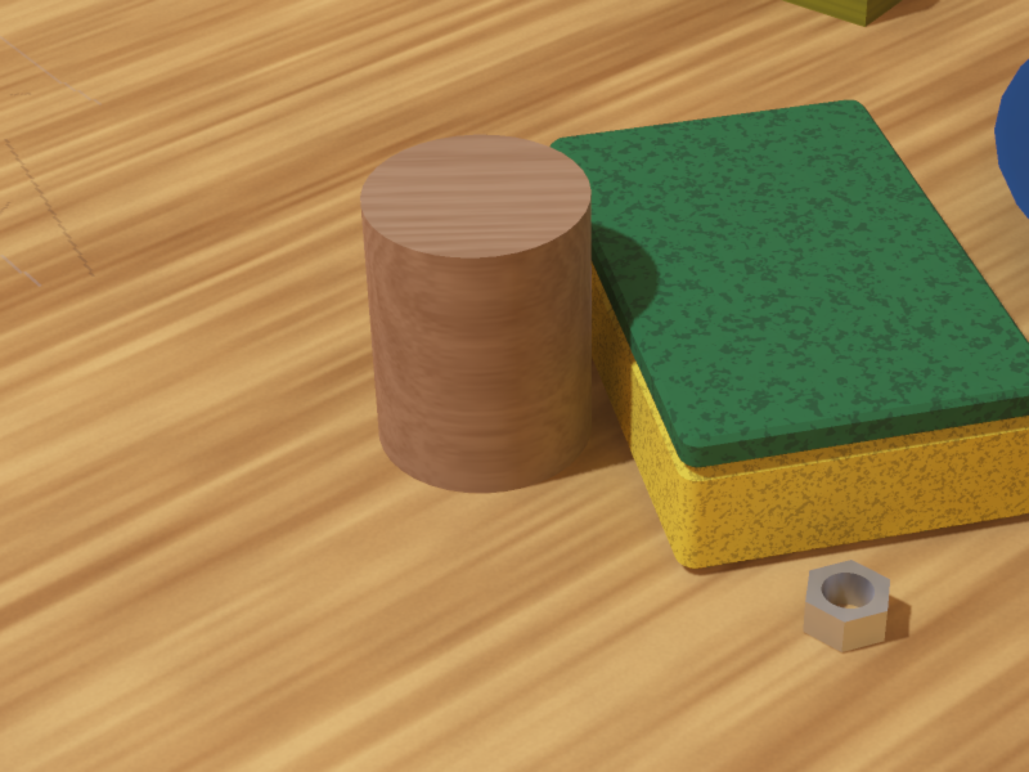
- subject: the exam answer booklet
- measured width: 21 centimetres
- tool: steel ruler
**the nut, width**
Looks like 1.3 centimetres.

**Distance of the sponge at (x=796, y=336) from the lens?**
36.2 centimetres from the camera.

